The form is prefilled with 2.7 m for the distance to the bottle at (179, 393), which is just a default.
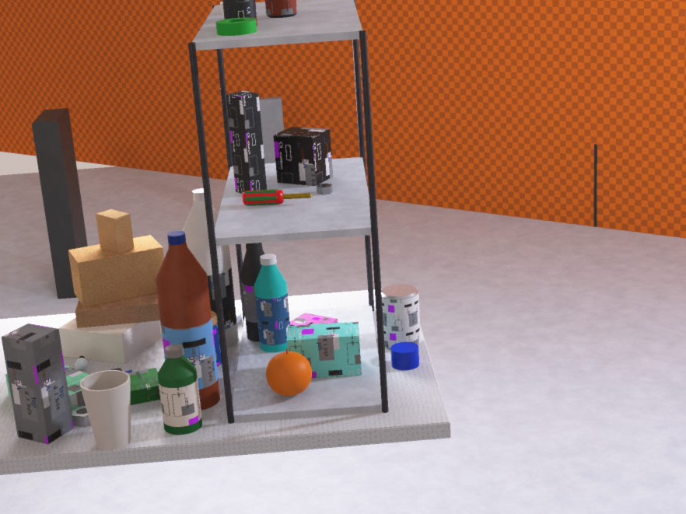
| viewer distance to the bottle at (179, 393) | 1.98 m. |
